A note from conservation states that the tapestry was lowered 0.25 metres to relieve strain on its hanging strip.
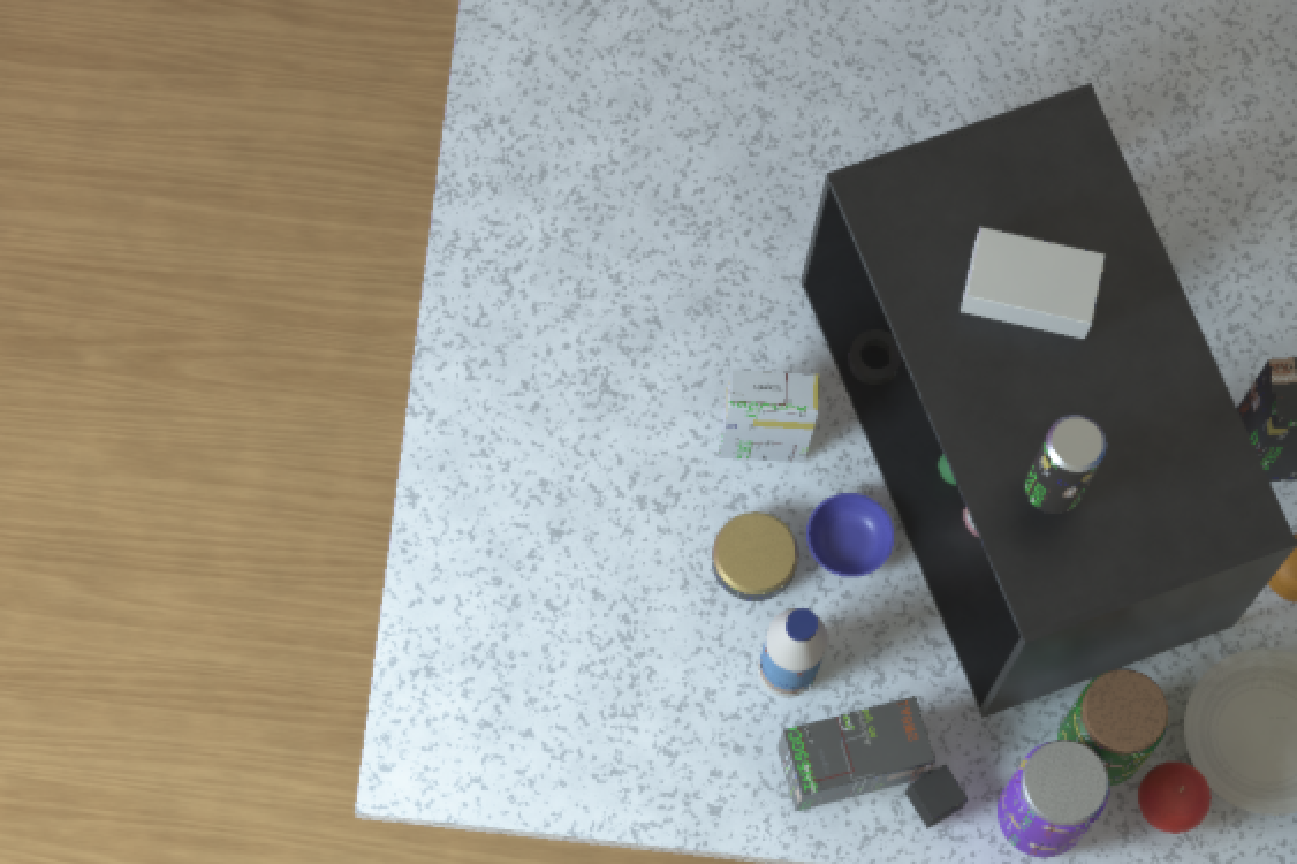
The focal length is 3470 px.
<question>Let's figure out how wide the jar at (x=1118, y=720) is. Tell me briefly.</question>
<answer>Looks like 0.08 metres.</answer>
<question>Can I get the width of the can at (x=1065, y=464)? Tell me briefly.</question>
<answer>Close to 0.05 metres.</answer>
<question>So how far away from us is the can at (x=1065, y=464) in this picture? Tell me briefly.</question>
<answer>Its depth is about 3.04 metres.</answer>
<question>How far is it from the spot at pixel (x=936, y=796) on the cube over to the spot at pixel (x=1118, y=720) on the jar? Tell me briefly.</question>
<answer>I'd say 0.2 metres.</answer>
